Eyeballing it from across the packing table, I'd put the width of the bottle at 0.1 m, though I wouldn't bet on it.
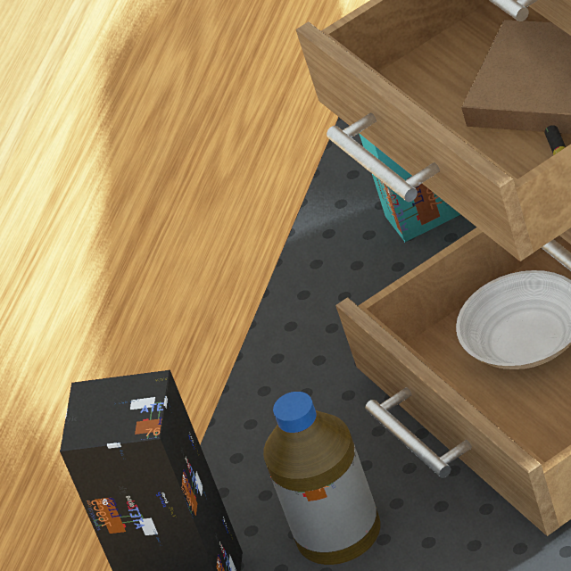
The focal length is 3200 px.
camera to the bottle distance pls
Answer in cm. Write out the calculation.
True size ≈ 6.7 cm
Edge pixels: (277, 492), (360, 462)
Apparent size = √((360 − 277)² + (492 − 462)²) = 88 px
Distance from the camera = focal length × true size / apparent size = 3200 × 6.7 / 88 = 243.6 cm
